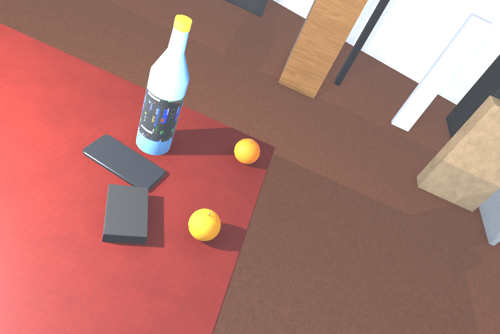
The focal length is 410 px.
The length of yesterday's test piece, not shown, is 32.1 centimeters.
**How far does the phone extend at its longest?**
15.9 centimeters

